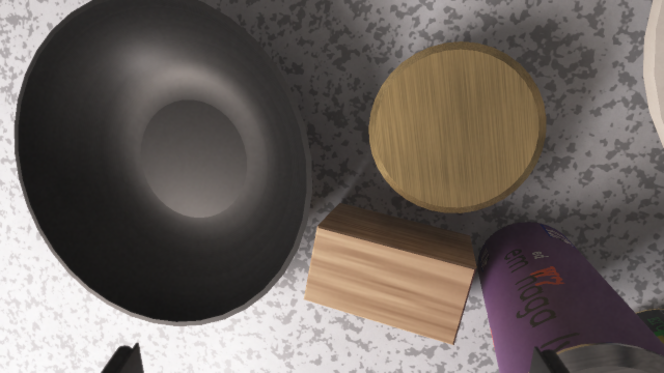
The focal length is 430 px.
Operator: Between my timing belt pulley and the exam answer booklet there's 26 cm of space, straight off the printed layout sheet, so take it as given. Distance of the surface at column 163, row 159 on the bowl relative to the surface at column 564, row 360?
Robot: 25.4 cm
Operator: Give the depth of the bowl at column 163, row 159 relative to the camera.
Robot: 28.7 cm
